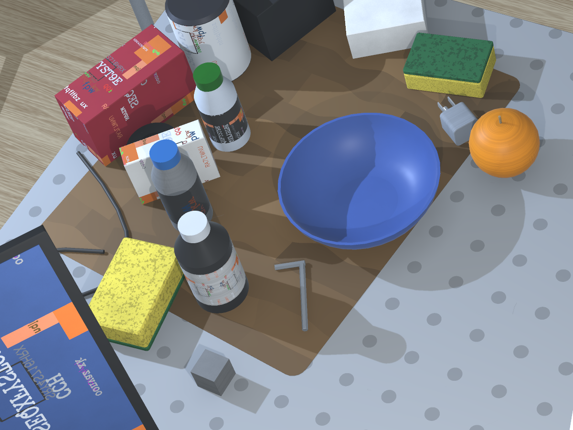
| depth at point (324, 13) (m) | 1.9 |
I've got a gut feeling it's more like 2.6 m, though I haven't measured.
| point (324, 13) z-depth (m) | 1.9 |
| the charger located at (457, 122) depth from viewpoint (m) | 1.8 |
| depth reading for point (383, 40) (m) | 1.9 |
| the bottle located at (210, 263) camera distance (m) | 1.7 |
